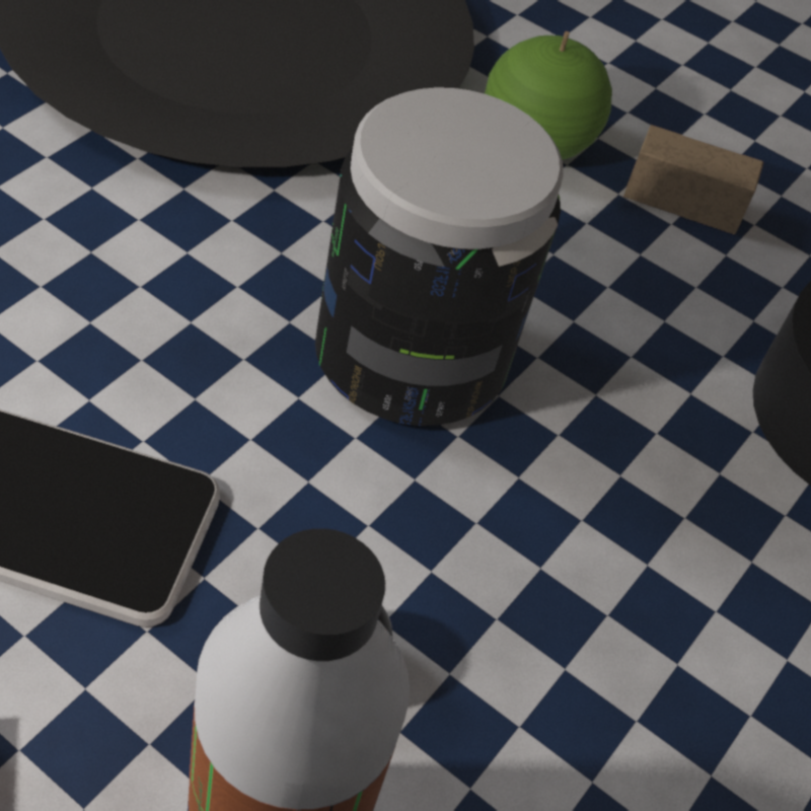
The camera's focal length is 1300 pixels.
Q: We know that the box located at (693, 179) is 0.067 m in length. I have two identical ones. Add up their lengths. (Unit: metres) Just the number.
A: 0.134
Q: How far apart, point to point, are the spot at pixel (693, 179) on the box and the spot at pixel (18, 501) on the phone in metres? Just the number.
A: 0.419
